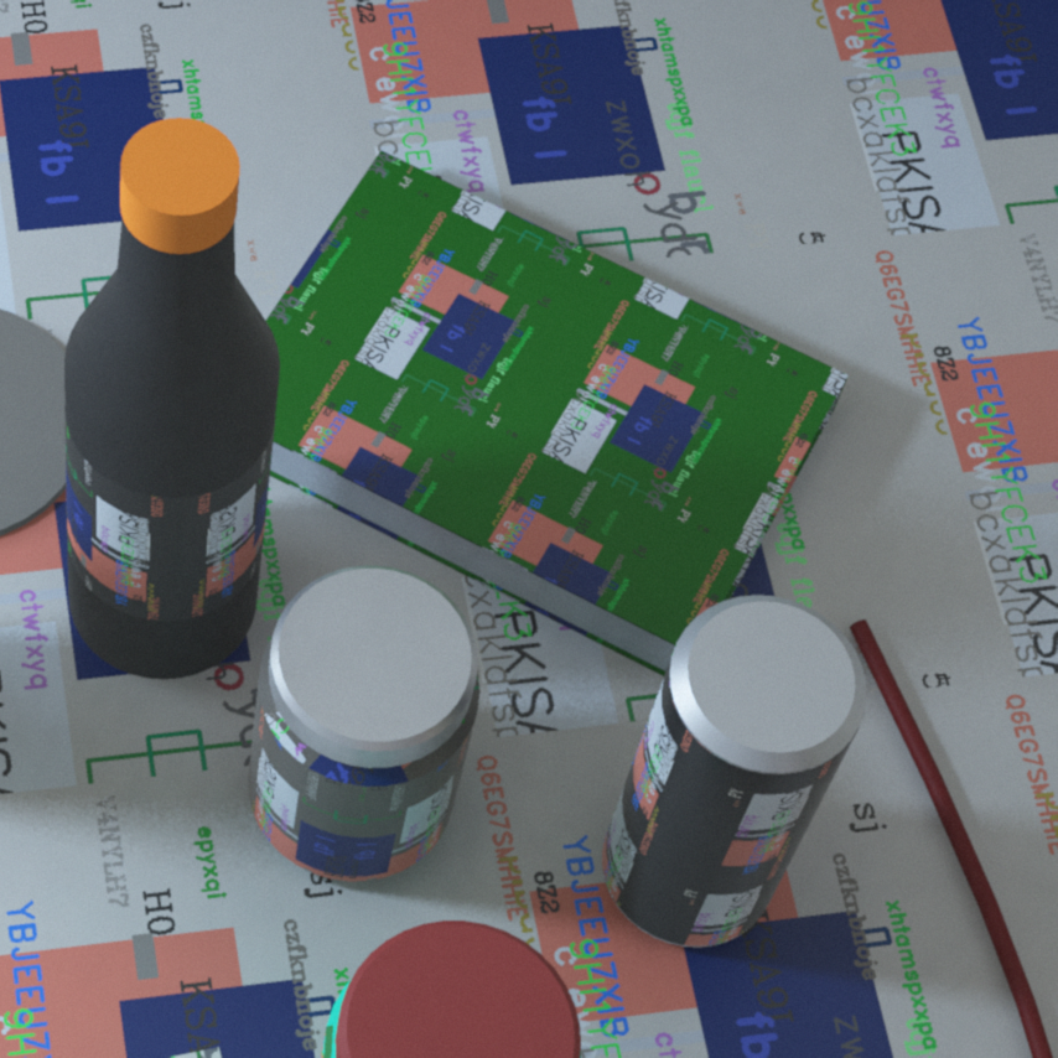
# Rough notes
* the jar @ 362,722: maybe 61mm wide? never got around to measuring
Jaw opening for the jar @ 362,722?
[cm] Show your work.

Distance ~ 86.0 cm
Opposite edges: (256, 710), (470, 736)
Size in the image = sqrt((470 - 256)**2 + (736 - 710)**2) = 216 px
Focal length ~ 3030 px
True size = distance * size in the image / focal length = 86.0 * 216 / 3030 = 6.1 cm
